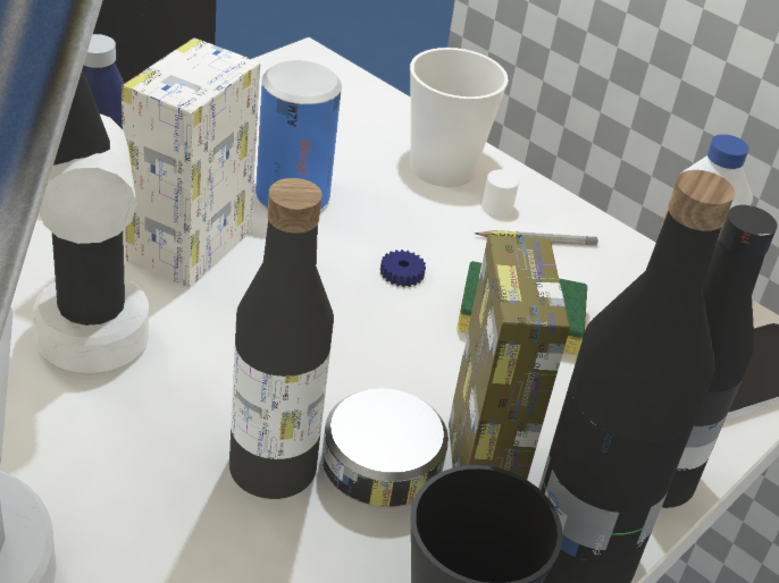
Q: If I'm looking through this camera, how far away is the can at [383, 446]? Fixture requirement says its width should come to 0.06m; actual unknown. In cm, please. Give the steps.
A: Real size ≈ 8.2 cm
Opposite edges: (324, 438), (444, 457)
Size in pixels = √((444 - 324)² + (457 - 438)²) = 121 px
Focal length ≈ 1200 px
Depth = focal length · real size / size in pixels = 1200 · 8.2 / 121 = 81.3 cm
